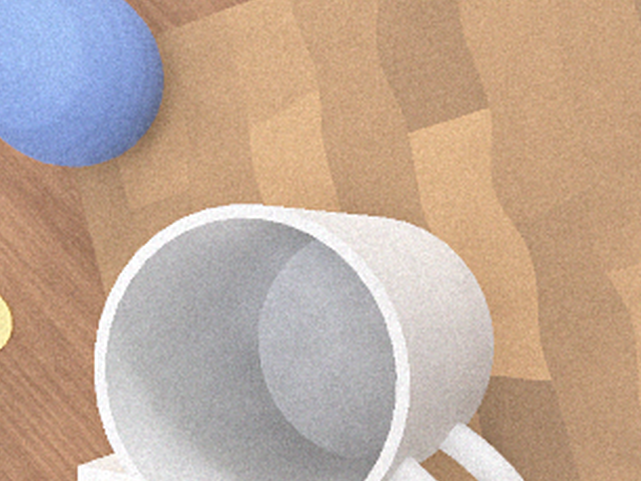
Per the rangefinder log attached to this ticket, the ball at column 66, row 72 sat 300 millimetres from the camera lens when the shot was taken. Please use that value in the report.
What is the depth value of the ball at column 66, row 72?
300 millimetres
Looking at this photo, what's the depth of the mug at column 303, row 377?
324 millimetres
